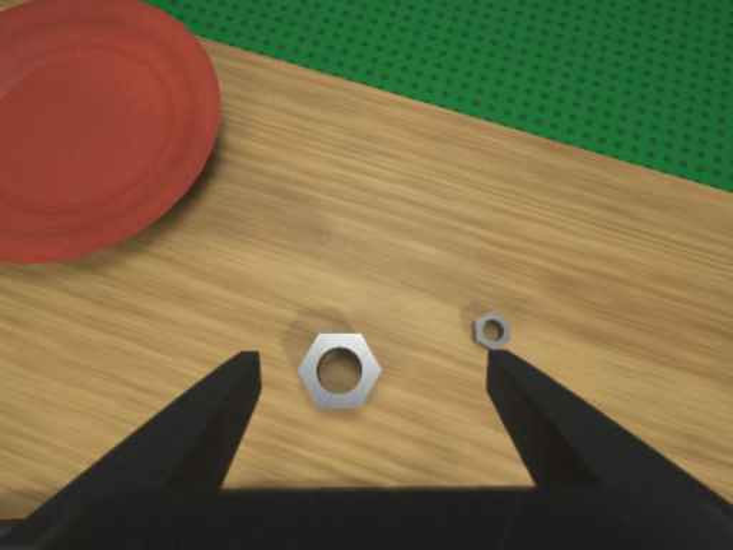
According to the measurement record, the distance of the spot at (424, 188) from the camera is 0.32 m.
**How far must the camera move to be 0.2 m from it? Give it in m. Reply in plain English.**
That would be 0.12 m.

